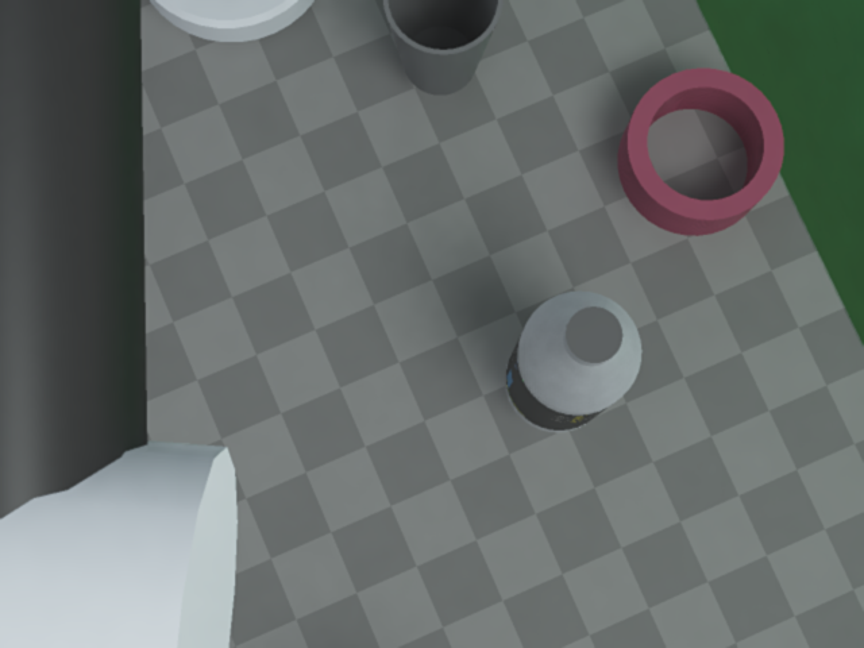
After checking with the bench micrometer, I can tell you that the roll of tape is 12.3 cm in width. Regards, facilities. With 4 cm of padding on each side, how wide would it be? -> 20.3 cm
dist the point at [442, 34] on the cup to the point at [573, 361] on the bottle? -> 35.3 cm
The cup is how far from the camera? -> 111.8 cm
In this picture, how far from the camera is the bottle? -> 87.7 cm
